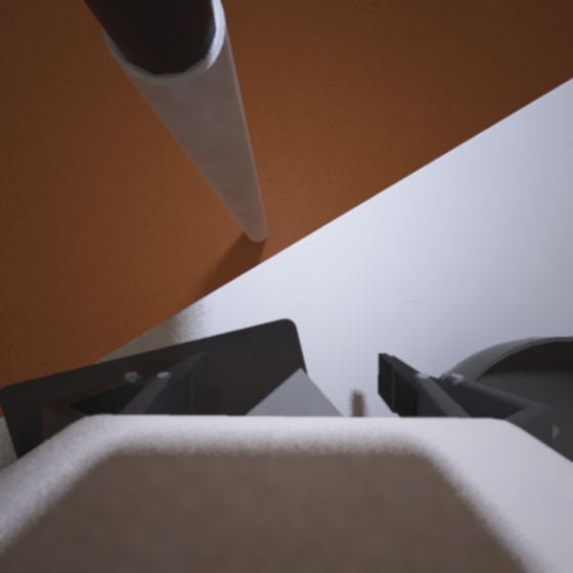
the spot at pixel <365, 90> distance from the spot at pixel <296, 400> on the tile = 49.5 inches
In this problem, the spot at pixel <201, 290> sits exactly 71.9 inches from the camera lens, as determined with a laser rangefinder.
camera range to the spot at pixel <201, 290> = 71.9 inches
